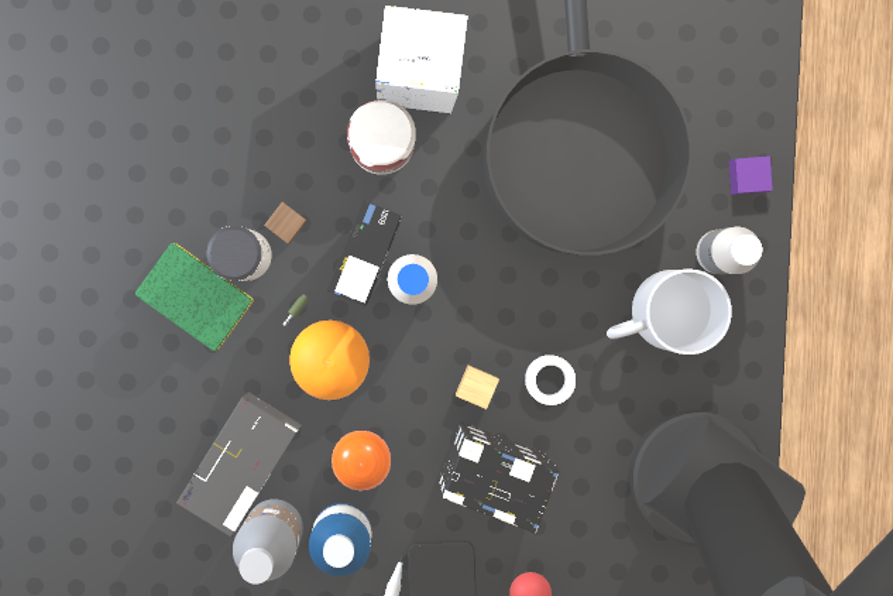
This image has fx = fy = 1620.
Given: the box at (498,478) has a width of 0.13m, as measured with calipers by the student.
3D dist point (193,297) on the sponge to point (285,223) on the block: 0.15m
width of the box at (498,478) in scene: 0.13m
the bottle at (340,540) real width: 0.07m
